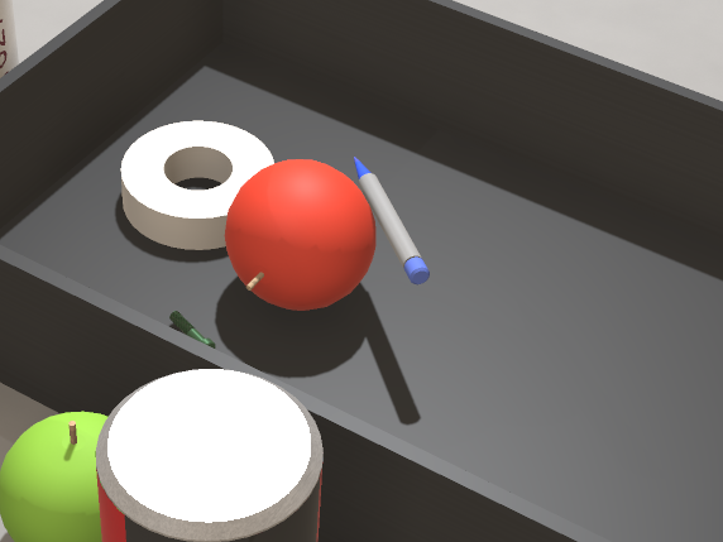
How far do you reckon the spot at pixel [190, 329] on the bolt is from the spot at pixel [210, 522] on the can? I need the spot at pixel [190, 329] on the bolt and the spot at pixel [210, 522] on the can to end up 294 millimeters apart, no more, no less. 212 millimeters
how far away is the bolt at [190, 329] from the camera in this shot 733 millimeters
